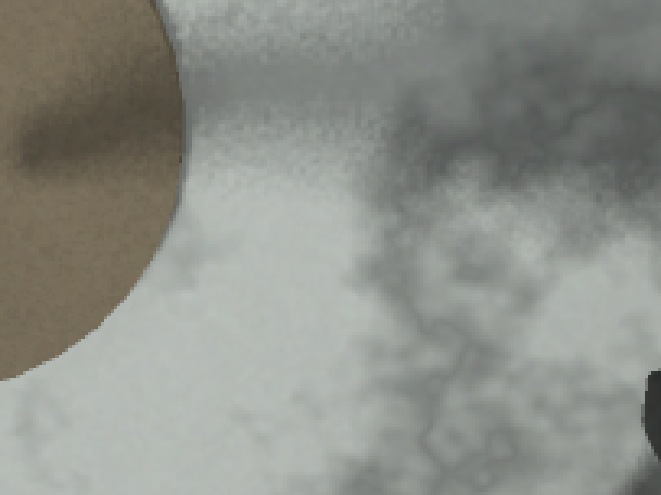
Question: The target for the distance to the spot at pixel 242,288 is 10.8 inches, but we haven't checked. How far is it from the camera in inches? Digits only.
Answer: 8.4

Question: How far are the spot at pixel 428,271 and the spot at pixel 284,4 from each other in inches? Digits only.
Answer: 1.8

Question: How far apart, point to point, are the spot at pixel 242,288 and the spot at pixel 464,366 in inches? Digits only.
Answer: 1.4

